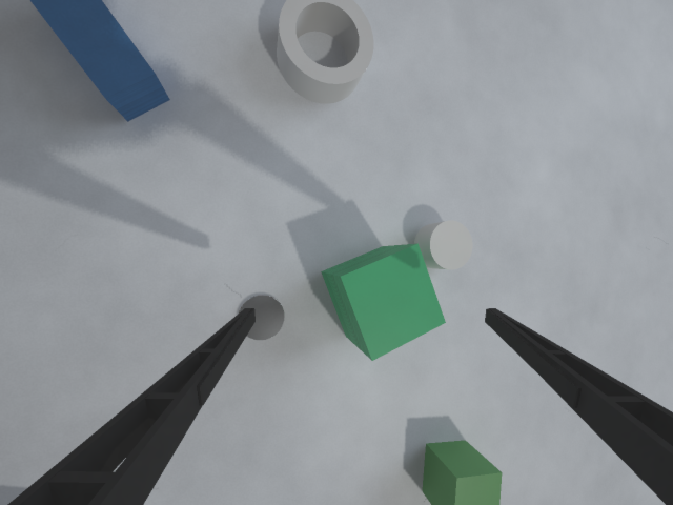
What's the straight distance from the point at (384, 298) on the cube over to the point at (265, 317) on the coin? About 6.3 cm, straight-line.
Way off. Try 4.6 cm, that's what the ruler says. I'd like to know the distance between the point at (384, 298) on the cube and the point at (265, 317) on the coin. It's 4.6 cm, as stated.
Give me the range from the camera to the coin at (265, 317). Depth: 10.8 cm.
